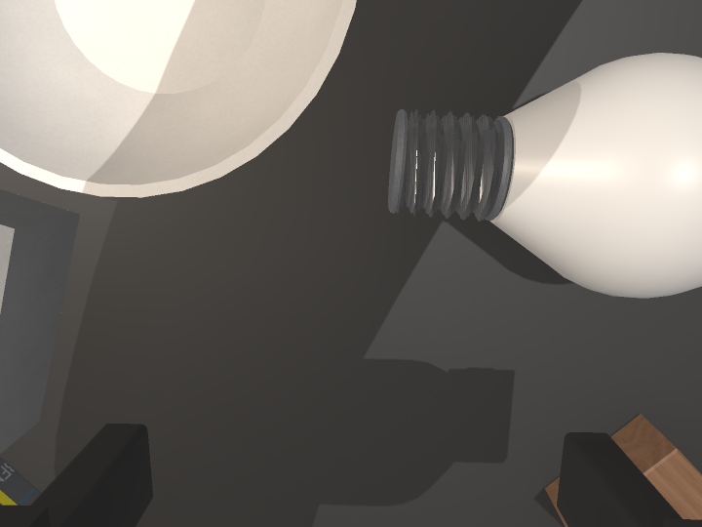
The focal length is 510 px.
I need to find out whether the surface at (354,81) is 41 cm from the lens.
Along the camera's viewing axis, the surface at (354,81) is 15 cm out.
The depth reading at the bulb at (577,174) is 10 cm.
